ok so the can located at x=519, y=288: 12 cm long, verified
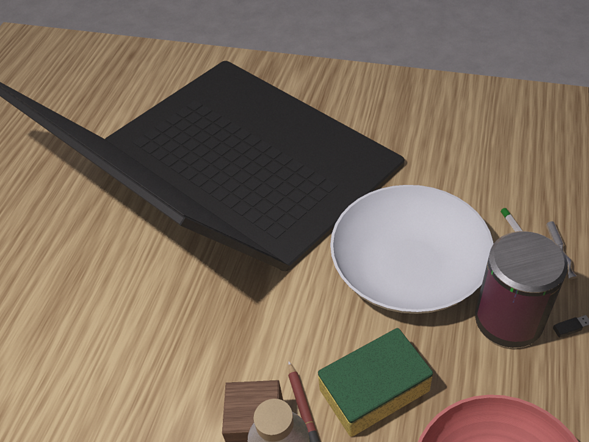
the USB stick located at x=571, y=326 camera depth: 69 cm
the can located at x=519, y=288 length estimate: 12 cm
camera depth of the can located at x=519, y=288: 60 cm
